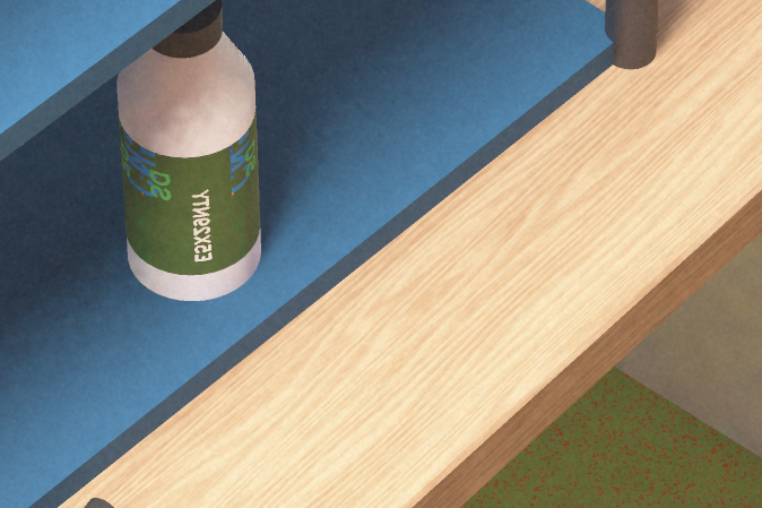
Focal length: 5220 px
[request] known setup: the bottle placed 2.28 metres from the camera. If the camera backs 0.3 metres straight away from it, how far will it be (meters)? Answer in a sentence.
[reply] Going by the figure you gave, it's 2.58 metres.
